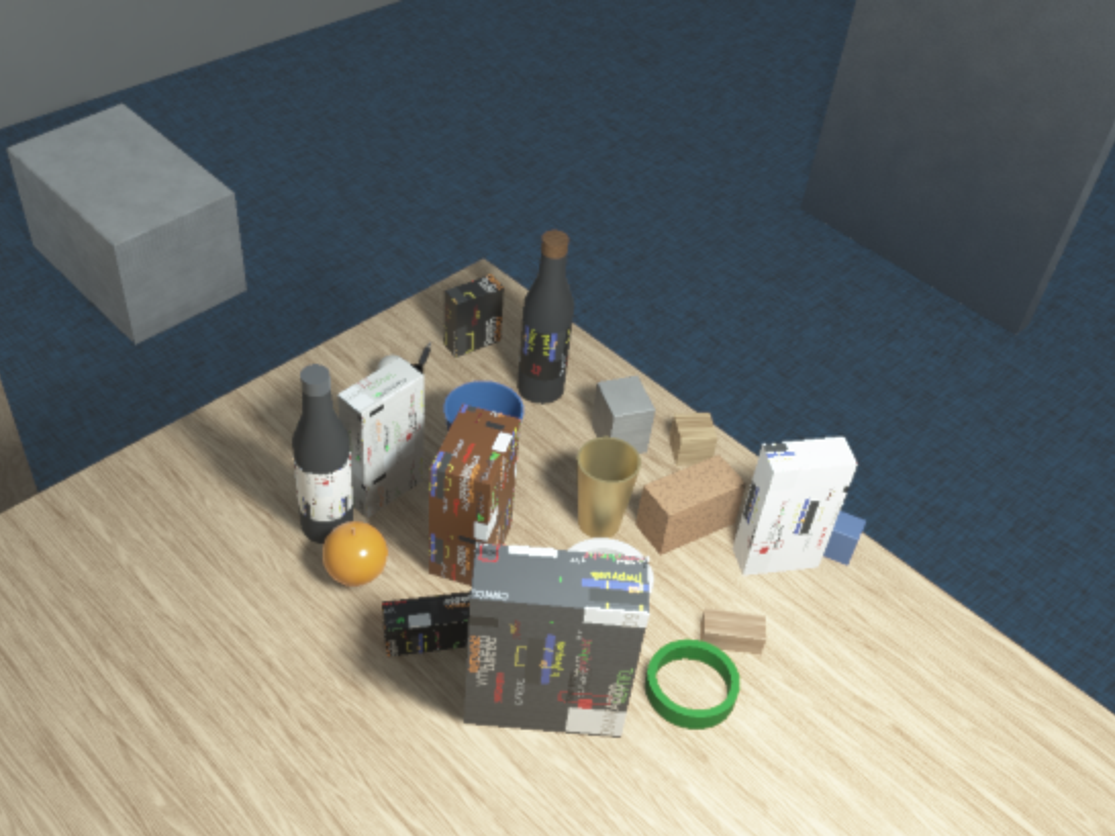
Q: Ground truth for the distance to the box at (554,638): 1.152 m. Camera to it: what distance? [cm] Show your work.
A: Distance from the camera = 115.2 cm, as given
There's nothing to calculate: the depth is 115.2 cm.
